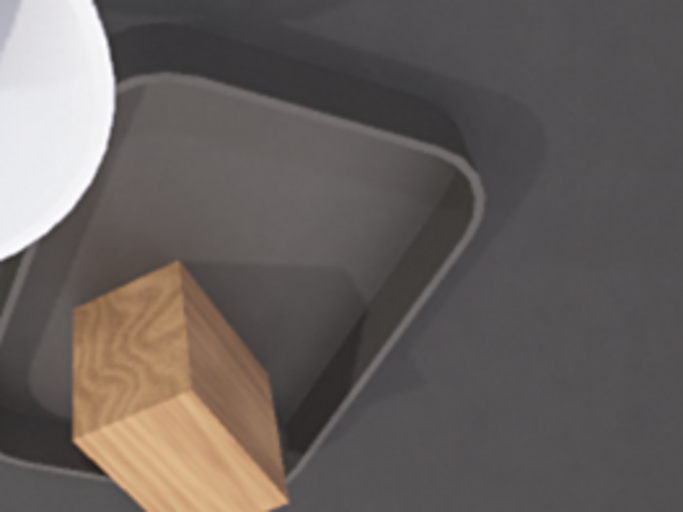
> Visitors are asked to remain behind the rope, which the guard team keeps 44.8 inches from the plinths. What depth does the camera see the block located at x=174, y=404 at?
12.5 inches
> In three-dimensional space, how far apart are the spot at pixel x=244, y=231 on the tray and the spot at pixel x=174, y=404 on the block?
2.5 inches
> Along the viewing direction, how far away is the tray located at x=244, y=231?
13.9 inches
